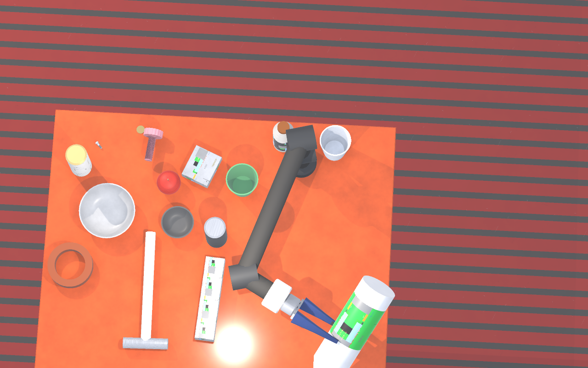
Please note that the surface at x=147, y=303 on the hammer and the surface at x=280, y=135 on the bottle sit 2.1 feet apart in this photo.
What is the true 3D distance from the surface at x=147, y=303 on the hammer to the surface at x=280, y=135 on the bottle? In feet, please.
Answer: 2.1
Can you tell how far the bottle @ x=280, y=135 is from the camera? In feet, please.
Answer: 19.3
